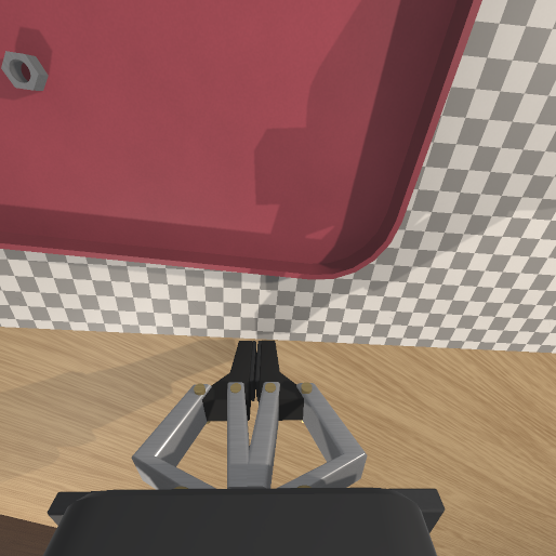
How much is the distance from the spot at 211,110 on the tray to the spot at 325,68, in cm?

4.1 cm

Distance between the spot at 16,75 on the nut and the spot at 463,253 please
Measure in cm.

18.5 cm

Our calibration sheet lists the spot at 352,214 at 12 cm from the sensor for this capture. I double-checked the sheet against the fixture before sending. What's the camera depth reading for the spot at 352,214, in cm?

12 cm

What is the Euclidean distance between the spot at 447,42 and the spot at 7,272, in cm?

19.7 cm

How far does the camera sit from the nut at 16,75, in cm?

9 cm

